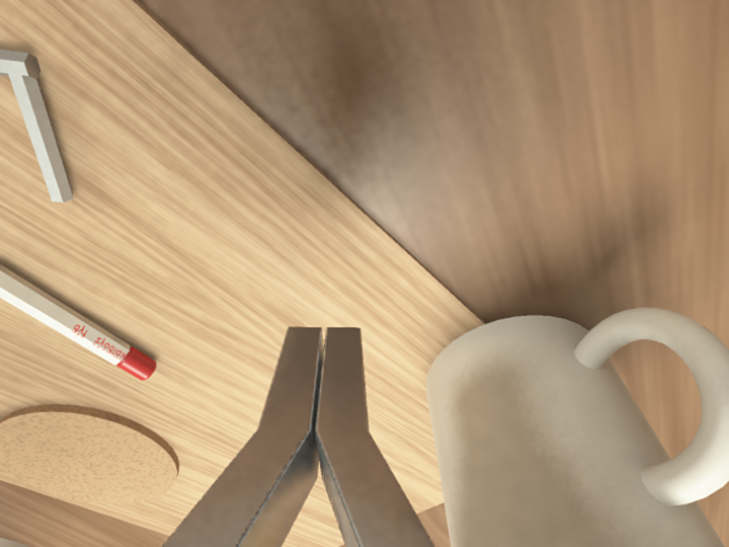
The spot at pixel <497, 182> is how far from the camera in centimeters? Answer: about 13.4 centimeters
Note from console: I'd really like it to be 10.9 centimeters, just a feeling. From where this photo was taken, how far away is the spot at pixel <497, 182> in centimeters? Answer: about 13.4 centimeters
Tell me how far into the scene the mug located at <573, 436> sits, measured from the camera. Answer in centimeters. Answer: about 12.5 centimeters
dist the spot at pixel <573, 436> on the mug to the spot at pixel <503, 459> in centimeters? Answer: about 2.1 centimeters
